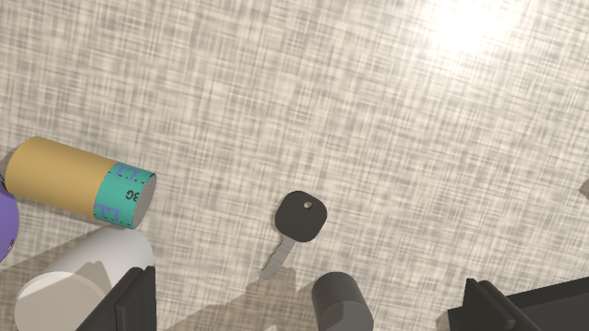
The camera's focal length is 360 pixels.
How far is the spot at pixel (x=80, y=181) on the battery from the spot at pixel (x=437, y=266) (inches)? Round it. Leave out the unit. 7
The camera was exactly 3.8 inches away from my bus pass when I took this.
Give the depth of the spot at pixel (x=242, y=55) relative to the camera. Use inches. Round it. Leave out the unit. 6
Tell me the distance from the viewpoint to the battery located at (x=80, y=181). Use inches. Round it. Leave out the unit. 6
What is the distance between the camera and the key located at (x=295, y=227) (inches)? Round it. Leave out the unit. 7
